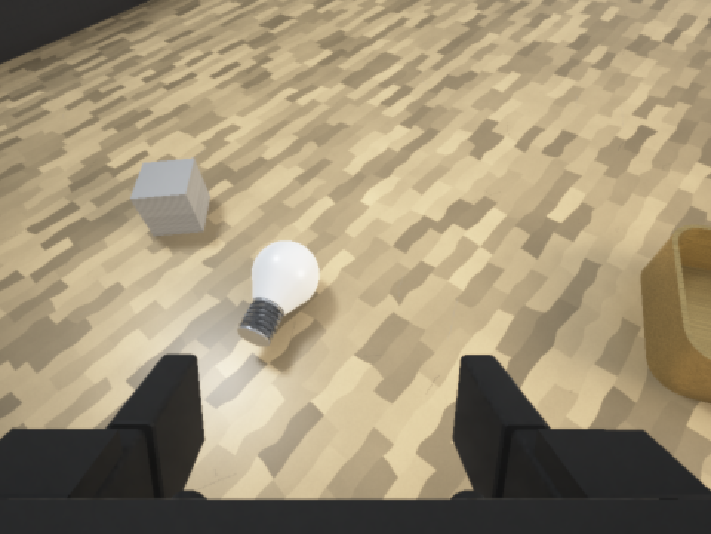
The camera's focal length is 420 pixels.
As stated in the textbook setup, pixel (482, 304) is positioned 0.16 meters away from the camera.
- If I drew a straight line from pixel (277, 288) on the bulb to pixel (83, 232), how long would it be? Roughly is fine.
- Straight line: 0.11 meters.
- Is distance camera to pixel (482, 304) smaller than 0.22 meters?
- Yes.
